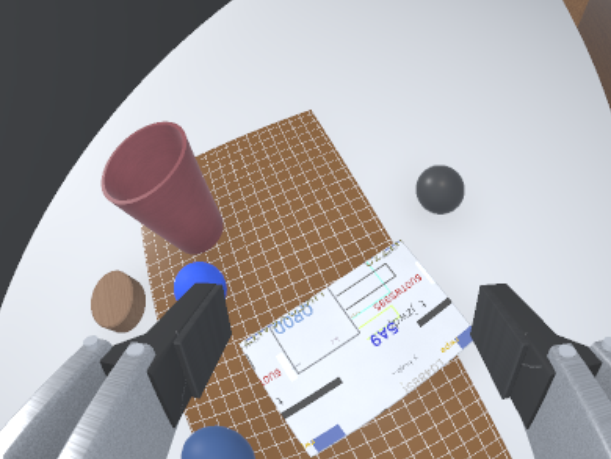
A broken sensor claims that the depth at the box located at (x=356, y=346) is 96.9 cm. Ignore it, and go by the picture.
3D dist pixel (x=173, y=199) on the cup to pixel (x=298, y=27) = 40.1 cm
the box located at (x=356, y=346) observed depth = 20.2 cm
